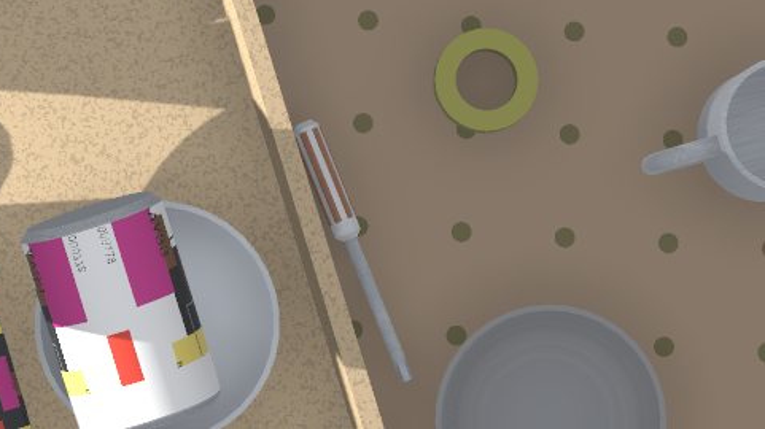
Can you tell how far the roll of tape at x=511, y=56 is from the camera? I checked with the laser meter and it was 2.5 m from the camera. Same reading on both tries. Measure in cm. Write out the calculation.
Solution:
Distance from the camera = 250.0 cm (given)
No estimate is needed, so the answer is 250.0 cm.
